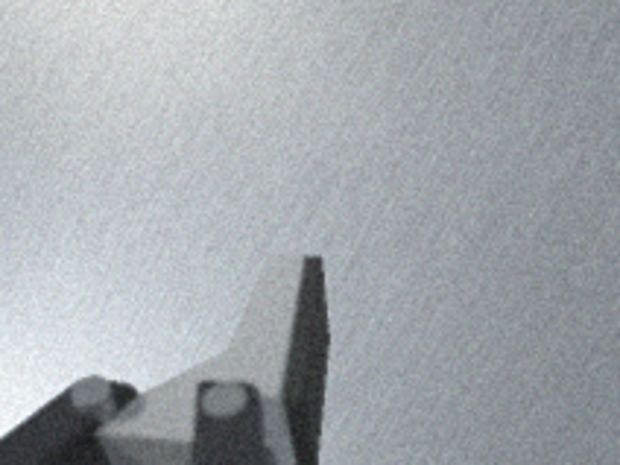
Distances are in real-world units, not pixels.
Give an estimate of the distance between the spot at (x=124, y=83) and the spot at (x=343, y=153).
86 mm.
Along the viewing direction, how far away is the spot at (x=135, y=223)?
229 mm.
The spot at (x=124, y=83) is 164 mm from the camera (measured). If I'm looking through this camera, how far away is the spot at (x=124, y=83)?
164 mm.
